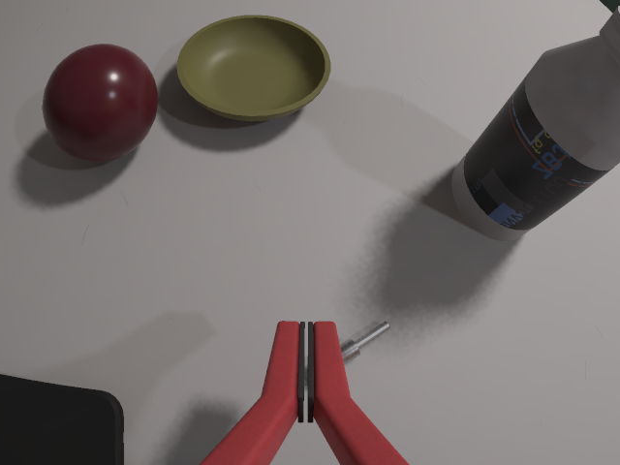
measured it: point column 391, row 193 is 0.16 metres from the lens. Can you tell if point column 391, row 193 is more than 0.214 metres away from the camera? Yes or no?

No.

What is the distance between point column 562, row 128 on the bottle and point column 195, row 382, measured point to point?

0.142 metres.

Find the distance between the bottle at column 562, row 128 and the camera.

0.099 metres.

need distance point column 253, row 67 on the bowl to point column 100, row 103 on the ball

0.083 metres.

